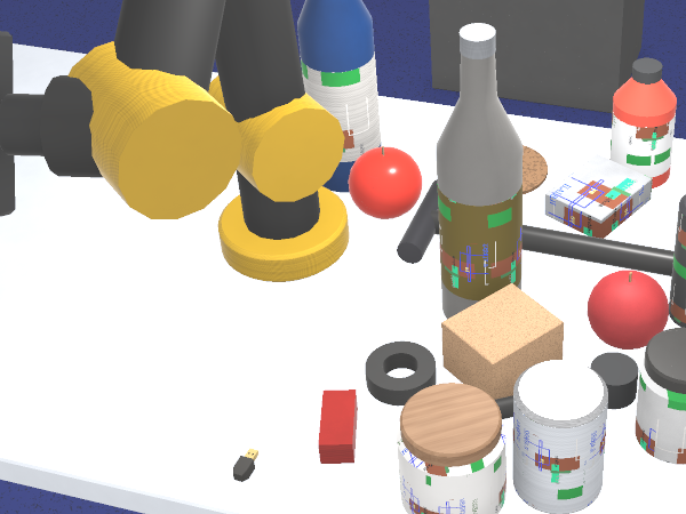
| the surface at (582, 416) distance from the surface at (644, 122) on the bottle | 44 cm |
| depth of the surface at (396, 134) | 153 cm |
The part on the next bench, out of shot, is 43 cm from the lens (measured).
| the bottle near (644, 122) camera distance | 136 cm |
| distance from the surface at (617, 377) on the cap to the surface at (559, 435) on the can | 16 cm |
